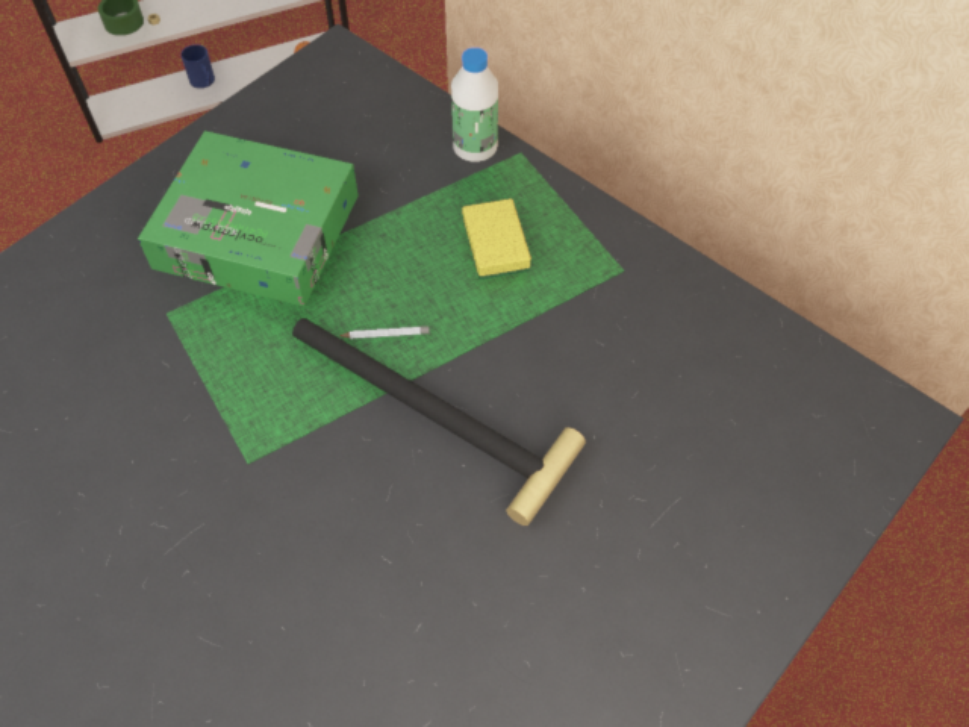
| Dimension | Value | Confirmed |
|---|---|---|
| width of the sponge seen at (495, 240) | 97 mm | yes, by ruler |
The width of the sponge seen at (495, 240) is 97 mm.
